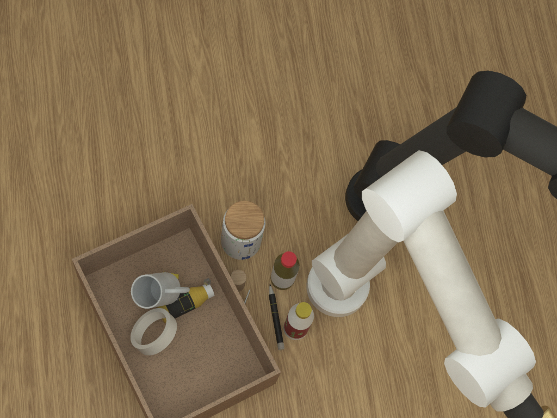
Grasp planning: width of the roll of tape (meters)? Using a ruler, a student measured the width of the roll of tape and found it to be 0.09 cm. 0.09 cm can't be right. It looks like about 0.09 m.
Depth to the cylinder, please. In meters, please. Around 2.15 m.
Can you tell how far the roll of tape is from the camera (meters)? Around 2.04 m.
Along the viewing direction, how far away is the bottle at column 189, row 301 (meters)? Around 2.13 m.
